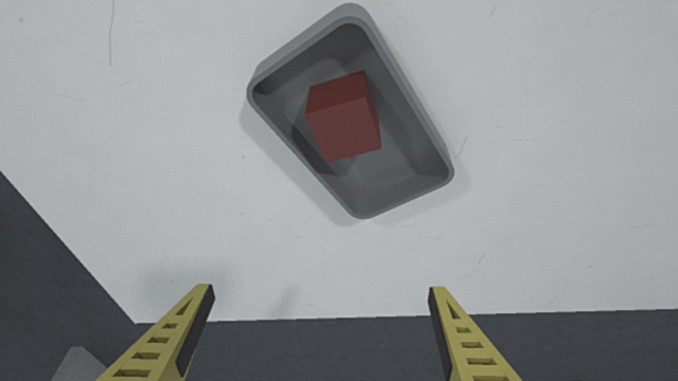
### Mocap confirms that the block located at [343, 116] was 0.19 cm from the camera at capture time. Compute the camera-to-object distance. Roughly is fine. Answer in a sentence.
Roughly 0.19 m. The 0.19 cm figure must have the wrong number or unit.

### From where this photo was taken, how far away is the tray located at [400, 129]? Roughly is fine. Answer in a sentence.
Its depth is about 0.23 m.

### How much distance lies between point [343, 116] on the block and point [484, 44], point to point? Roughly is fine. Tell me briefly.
Close to 0.08 m.

